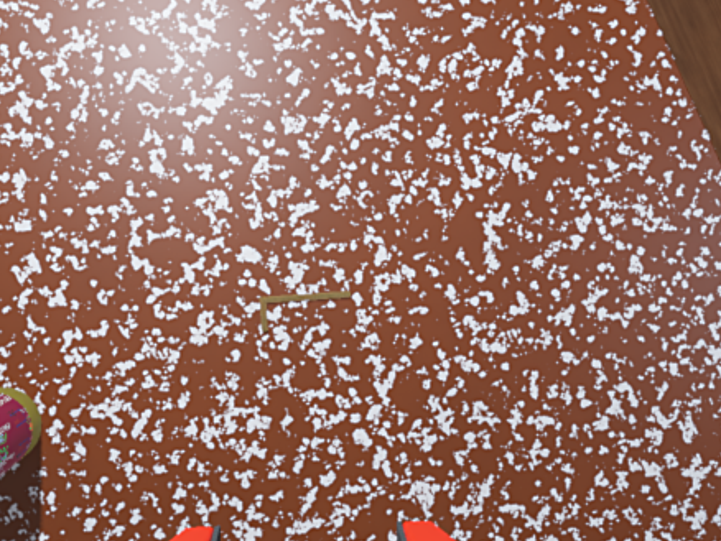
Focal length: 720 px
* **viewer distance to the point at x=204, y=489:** 0.42m
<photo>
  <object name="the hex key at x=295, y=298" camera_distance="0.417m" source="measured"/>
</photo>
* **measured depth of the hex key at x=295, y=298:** 0.417m
